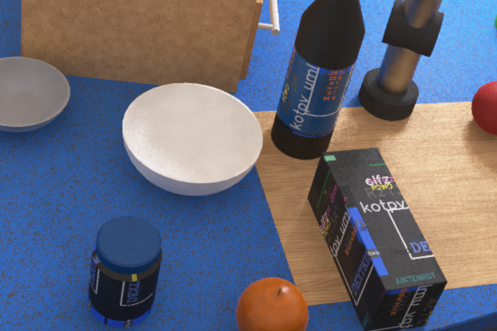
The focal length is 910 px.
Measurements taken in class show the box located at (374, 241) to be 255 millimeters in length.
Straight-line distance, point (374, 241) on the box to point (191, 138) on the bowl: 350 millimeters.
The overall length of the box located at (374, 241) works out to 255 millimeters.
